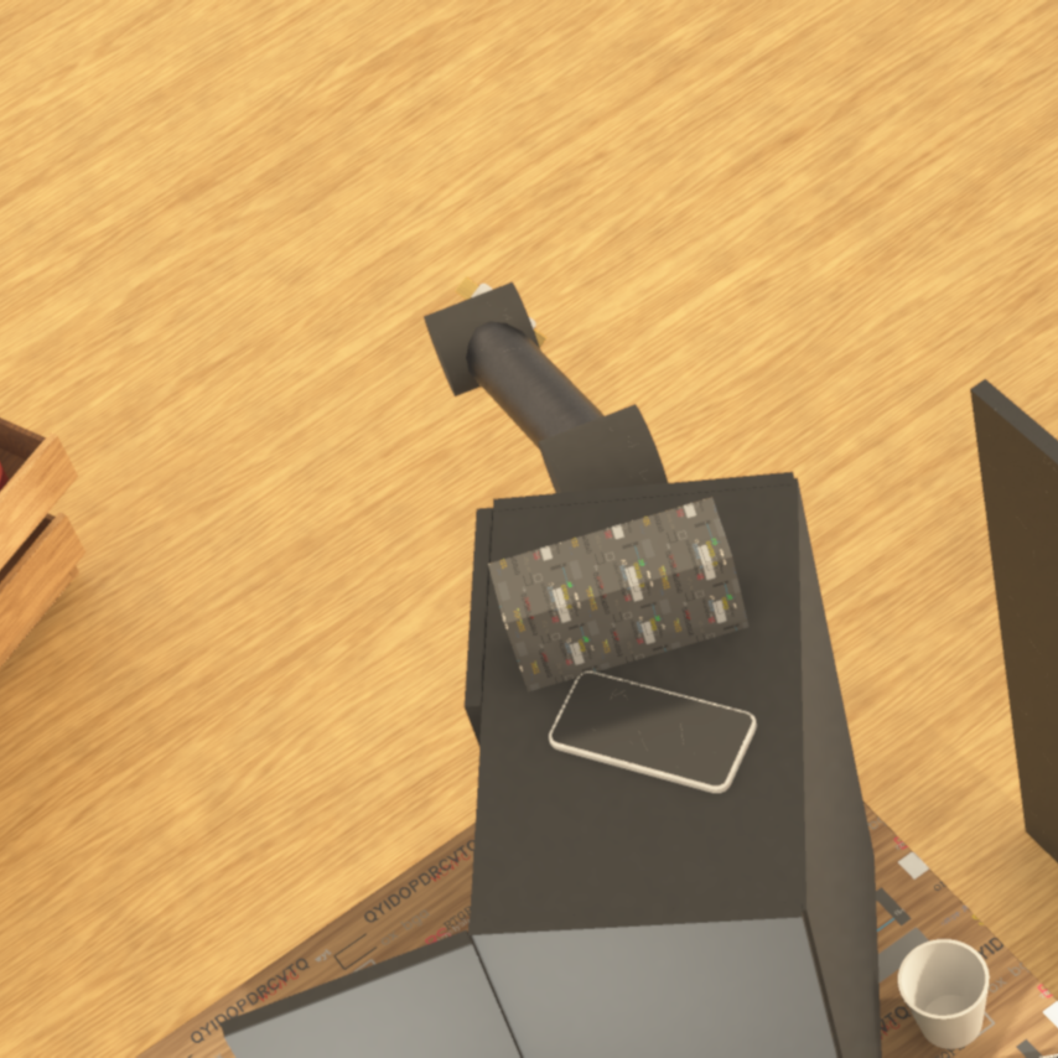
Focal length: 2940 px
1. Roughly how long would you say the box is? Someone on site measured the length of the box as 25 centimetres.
25 centimetres end to end.
